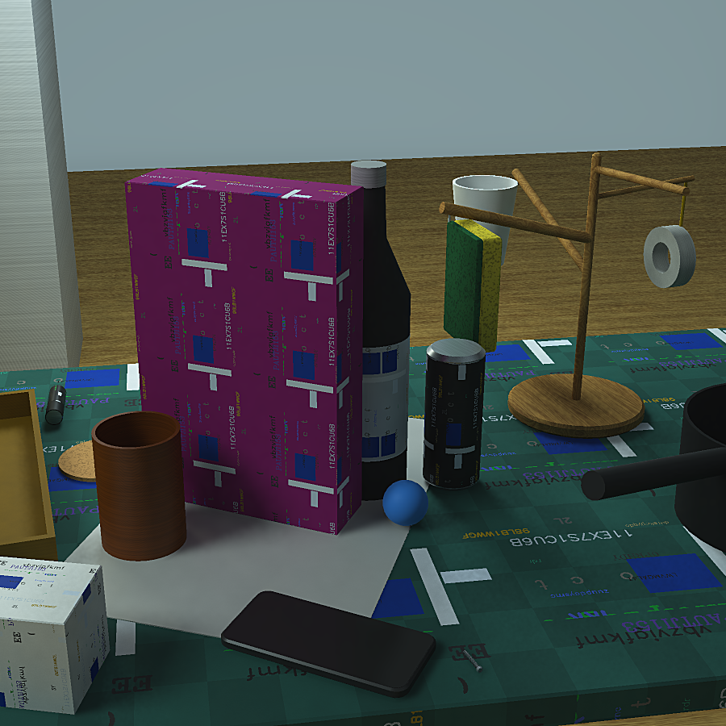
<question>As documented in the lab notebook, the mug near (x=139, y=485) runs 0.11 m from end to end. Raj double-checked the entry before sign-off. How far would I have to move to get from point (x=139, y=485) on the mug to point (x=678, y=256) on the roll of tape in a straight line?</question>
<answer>Straight line: 0.522 m.</answer>
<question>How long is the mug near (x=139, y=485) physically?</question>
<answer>It's 0.11 m long.</answer>
